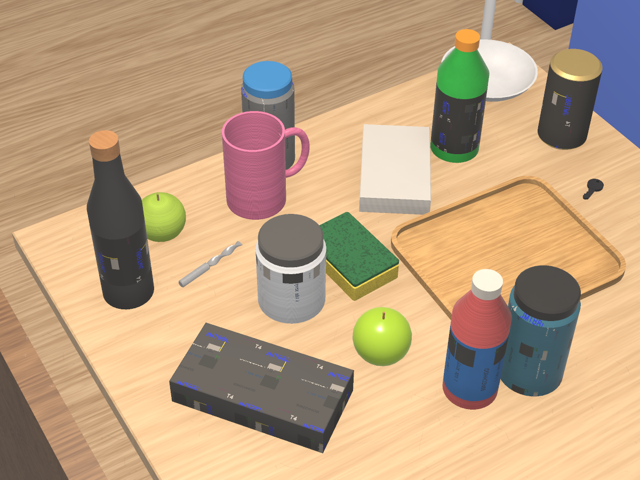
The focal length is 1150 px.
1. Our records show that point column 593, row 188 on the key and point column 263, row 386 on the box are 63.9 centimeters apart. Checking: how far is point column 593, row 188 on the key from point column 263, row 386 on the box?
63.9 centimeters
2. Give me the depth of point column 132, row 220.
~147.3 centimeters
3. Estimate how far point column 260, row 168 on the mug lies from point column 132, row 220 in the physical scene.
~23.8 centimeters
